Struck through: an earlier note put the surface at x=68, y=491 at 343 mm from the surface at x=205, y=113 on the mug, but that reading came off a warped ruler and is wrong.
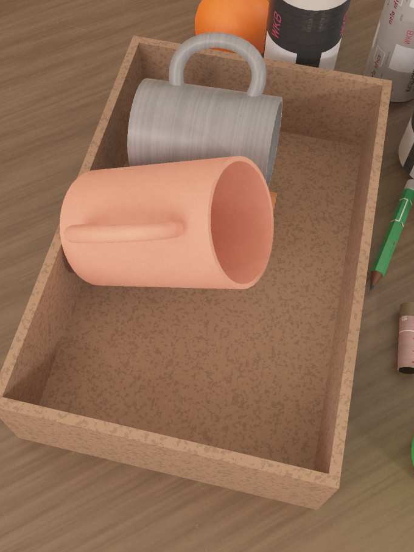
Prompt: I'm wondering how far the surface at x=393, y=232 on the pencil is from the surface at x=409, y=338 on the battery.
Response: ~89 mm.

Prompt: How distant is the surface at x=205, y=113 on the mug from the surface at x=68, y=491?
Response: ~259 mm.

